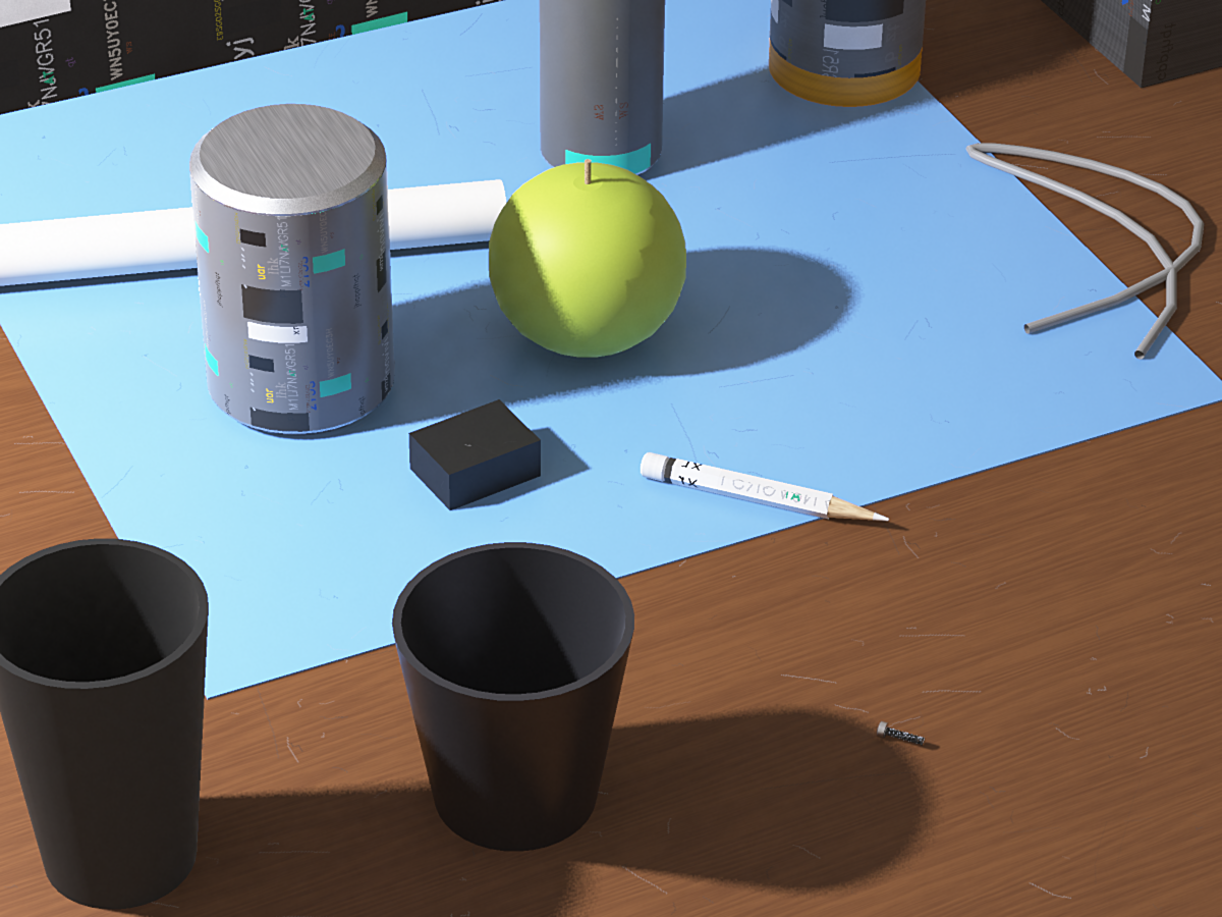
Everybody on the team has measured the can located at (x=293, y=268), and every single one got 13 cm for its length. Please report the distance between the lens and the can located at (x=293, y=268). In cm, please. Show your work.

Real size = 13.0 cm, as given
Opposite edges: (285, 104), (301, 434)
Apparent size = √((301 - 285)² + (434 - 104)²) = 330 px
Focal length ≈ 3370 px
Depth = focal length · real size / apparent size = 3370 · 13.0 / 330 = 132.8 cm
